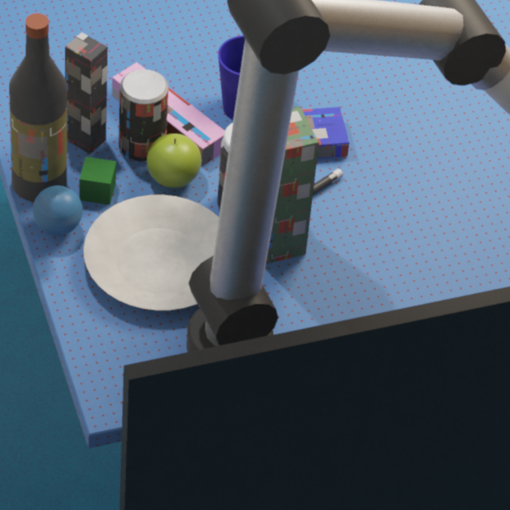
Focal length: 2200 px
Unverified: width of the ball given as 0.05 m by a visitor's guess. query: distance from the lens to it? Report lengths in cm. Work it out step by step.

Actual size ≈ 6.5 cm
Edge pixels: (33, 210), (82, 210)
Size in pixels = 82 - 33 = 49 px
Distance from the camera = focal length · actual size / size in pixels = 2200 · 6.5 / 49 = 291.8 cm
